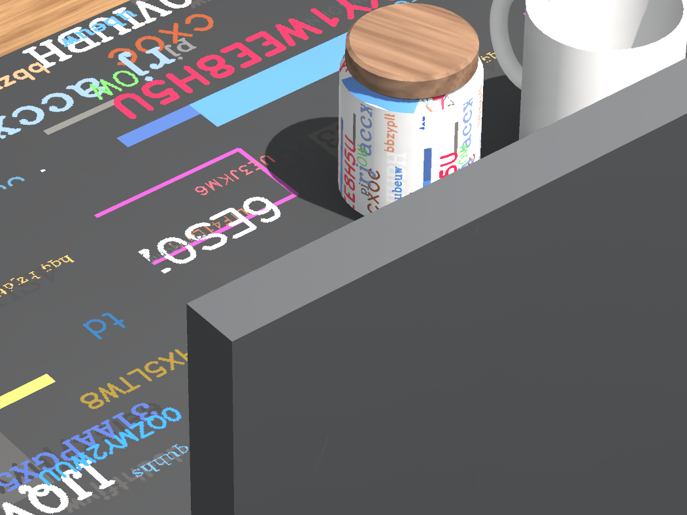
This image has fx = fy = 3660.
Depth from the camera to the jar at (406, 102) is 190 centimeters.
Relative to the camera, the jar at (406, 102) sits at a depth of 190 centimeters.
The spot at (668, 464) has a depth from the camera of 114 centimeters.
